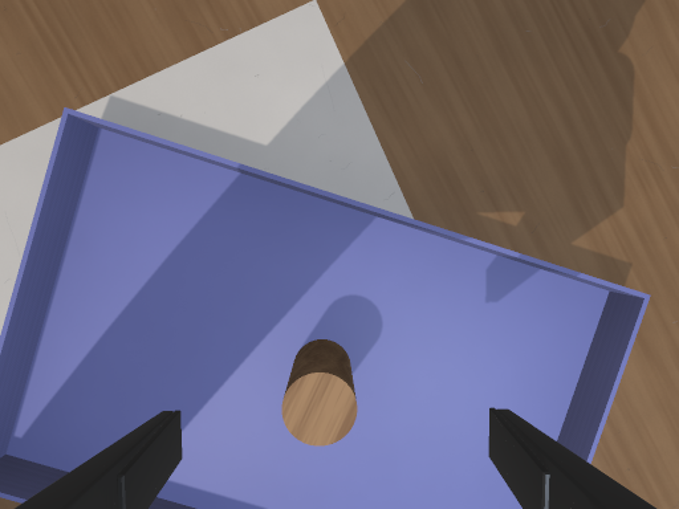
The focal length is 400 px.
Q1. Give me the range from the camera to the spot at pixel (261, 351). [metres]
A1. 0.213 meters

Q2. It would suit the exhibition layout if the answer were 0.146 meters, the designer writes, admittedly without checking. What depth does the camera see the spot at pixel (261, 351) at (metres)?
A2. 0.213 meters

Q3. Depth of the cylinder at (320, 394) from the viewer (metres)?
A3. 0.163 meters

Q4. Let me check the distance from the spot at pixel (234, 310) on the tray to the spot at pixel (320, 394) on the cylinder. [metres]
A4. 0.074 meters

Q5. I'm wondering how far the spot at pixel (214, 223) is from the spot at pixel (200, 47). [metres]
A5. 0.092 meters

